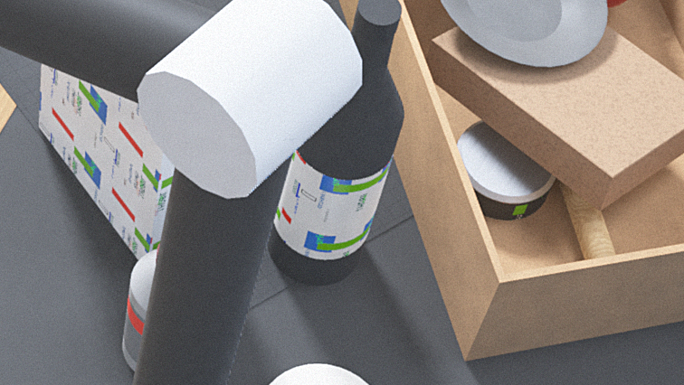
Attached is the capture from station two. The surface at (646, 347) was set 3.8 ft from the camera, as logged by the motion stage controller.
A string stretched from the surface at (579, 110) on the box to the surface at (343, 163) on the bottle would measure 0.6 ft.
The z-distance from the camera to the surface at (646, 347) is 3.8 ft.
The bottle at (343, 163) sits 3.4 ft from the camera.
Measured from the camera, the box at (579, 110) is 3.8 ft away.
